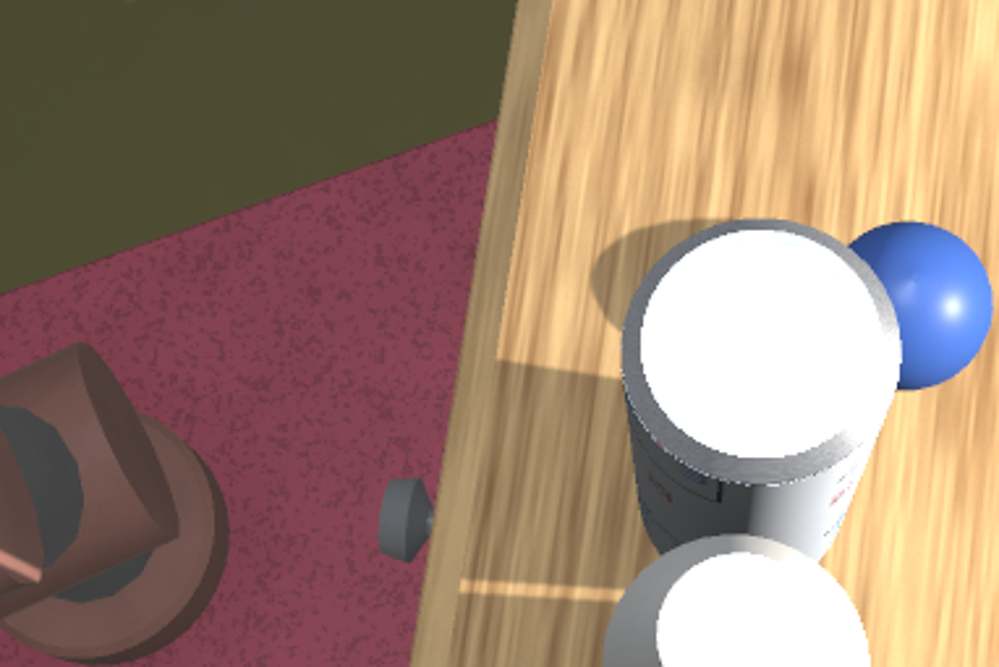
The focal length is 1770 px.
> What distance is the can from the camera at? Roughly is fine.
Somewhere near 0.33 m.
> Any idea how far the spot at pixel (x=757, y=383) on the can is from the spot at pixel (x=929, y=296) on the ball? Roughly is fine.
My estimate is 0.11 m.
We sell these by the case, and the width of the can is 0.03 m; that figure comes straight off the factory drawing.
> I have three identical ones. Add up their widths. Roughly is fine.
It works out to 0.09 m.
